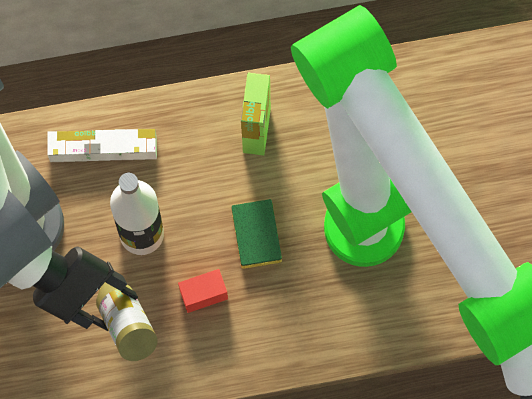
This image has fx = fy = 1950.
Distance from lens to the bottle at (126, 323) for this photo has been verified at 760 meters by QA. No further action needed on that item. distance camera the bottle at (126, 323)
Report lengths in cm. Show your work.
760 meters can't be right, so I'll go by the picture.
True span ~ 5.8 cm
Endpoints: (107, 329), (142, 311)
Span in pixels = sqrt((142 - 107)**2 + (329 - 311)**2) = 39 px
Distance from the camera = focal length * true span / span in pixels = 1950 * 5.8 / 39 = 290.0 cm
